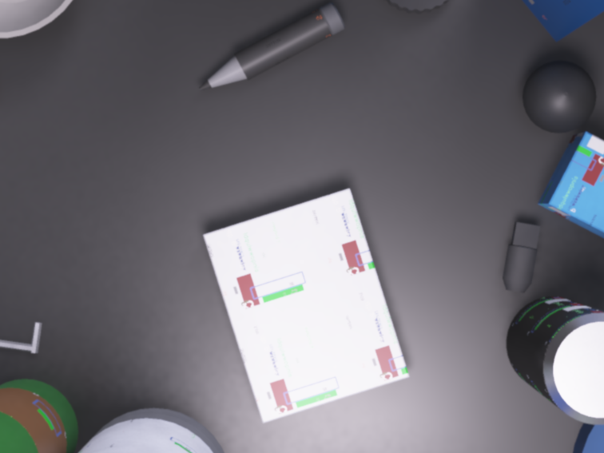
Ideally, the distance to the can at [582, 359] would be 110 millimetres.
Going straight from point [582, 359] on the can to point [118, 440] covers 226 millimetres.
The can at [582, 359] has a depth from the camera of 675 millimetres.
